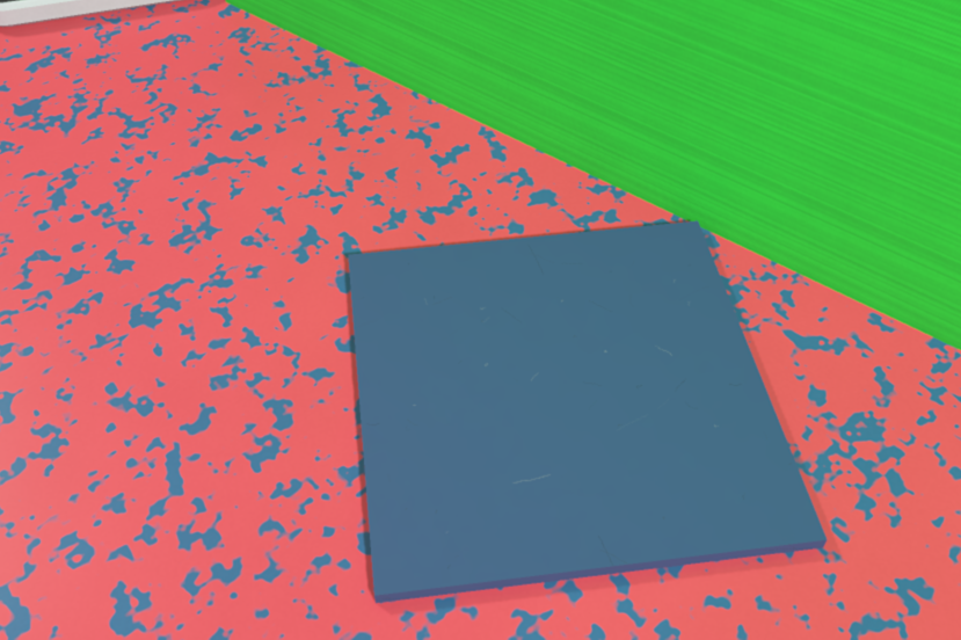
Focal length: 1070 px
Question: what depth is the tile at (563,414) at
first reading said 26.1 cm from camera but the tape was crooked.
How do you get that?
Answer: True size ≈ 8.2 cm
Edges: (362, 428), (765, 388)
Apparent size = √((765 - 362)² + (428 - 388)²) = 405 px
Depth = focal length · true size / apparent size = 1070 · 8.2 / 405 = 21.7 cm
